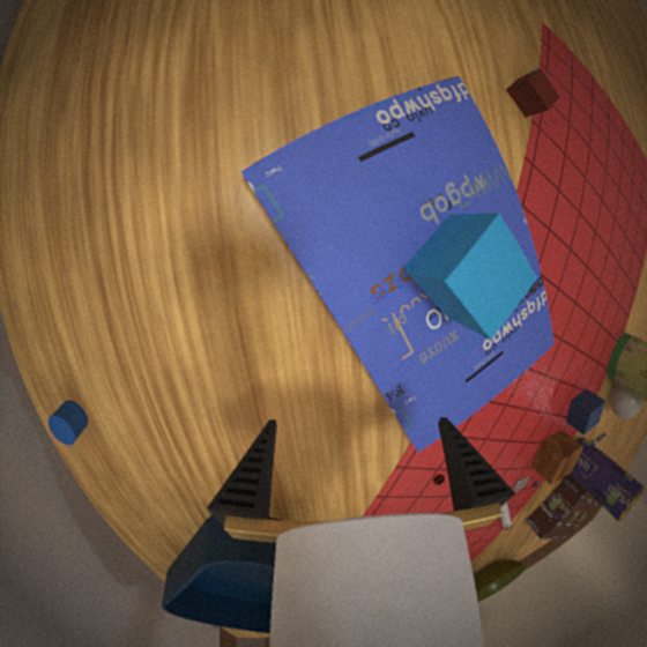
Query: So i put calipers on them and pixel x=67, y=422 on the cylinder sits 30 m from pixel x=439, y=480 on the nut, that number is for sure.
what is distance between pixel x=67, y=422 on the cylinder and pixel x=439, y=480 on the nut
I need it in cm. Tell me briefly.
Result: That 30 m doesn't fit this picture. I'd estimate 30 cm.
